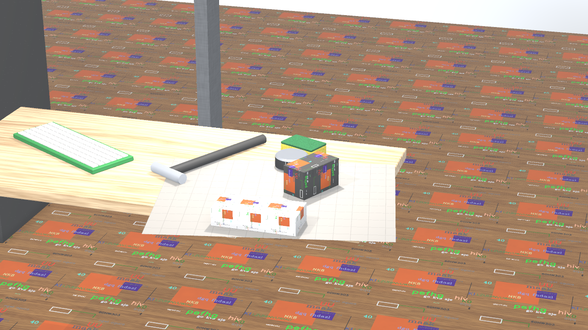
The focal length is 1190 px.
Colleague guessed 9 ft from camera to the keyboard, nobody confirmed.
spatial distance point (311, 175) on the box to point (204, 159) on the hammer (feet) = 1
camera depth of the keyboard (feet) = 10
